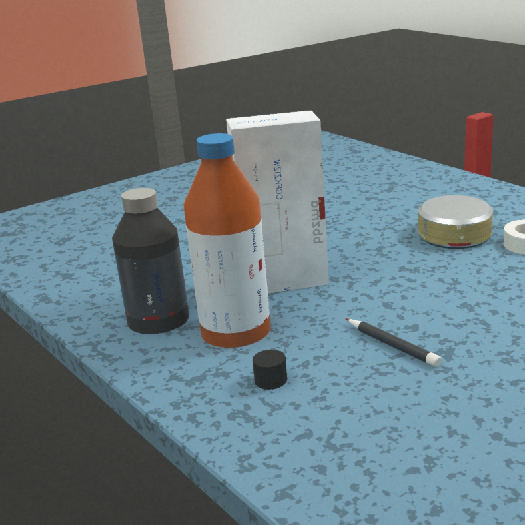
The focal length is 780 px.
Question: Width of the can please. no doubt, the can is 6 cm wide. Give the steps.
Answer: Actual size ≈ 6.0 cm (given)
So the width is 6.0 cm.
